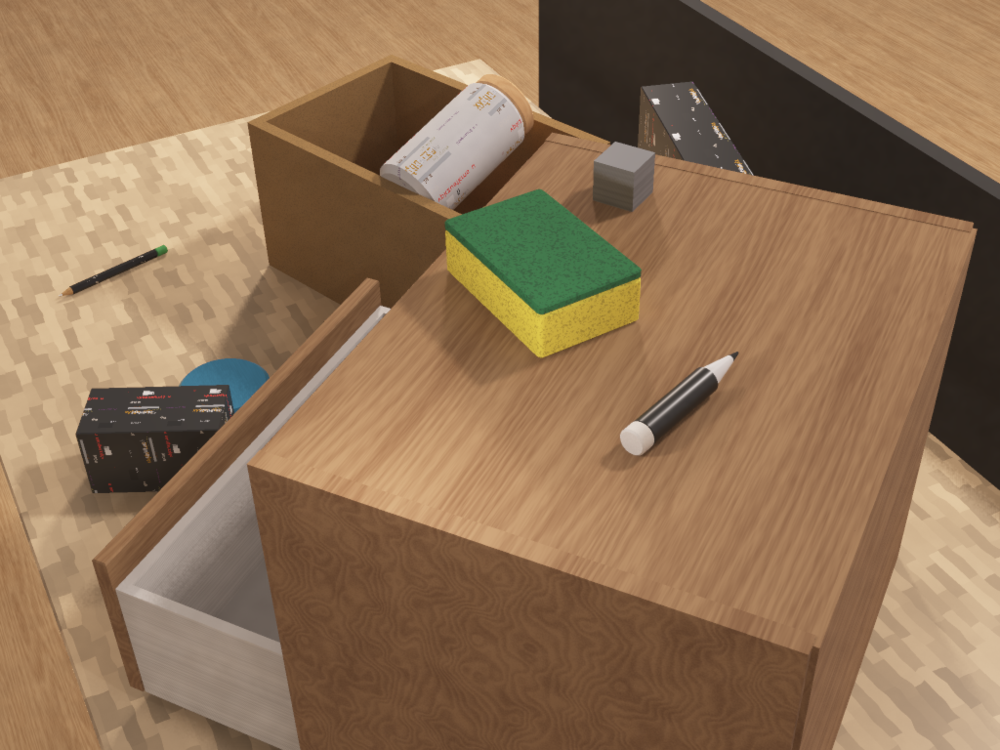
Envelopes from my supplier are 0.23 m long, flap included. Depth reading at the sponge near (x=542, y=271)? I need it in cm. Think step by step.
Physical span ≈ 8.2 cm
Edge pixels: (496, 317), (585, 224)
Apparent span = √((585 − 496)² + (317 − 224)²) = 129 px
Focal length ≈ 1330 px
Depth = focal length × physical span ÷ apparent span = 1330 × 8.2 ÷ 129 = 84.5 cm
